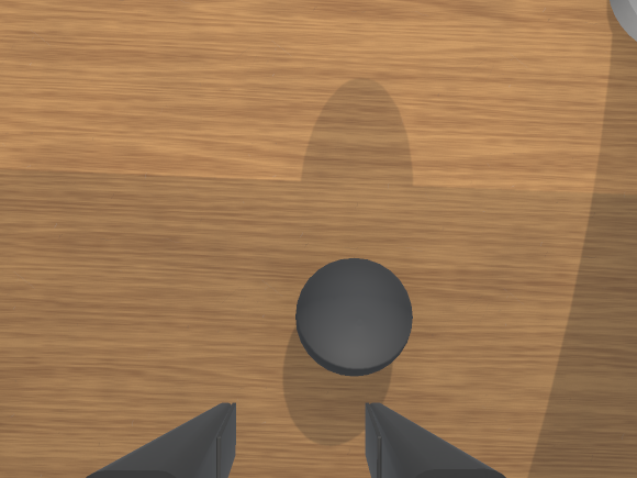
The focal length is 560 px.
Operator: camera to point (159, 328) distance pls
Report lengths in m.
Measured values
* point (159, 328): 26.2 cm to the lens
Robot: 0.262 m
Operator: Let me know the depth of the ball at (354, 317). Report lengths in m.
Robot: 0.215 m
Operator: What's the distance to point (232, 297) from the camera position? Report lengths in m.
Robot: 0.264 m
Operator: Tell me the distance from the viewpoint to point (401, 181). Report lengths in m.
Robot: 0.269 m
